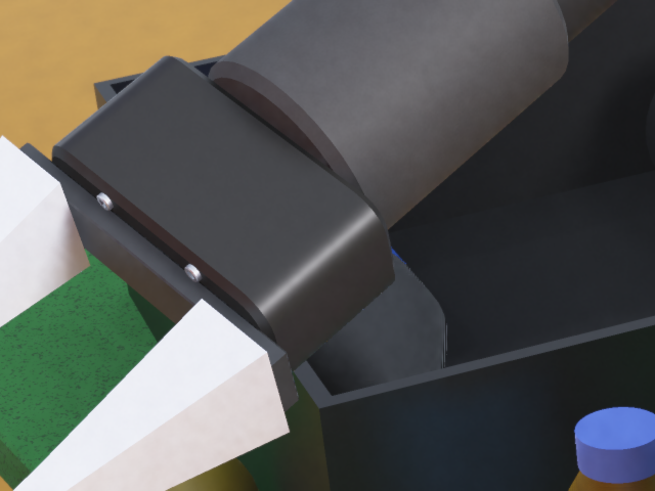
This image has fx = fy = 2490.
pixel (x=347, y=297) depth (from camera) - 0.626m
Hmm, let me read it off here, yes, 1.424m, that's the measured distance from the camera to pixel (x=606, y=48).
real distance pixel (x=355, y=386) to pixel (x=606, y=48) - 0.355m
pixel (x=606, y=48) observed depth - 1.424m
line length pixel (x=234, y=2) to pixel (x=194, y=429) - 4.068m
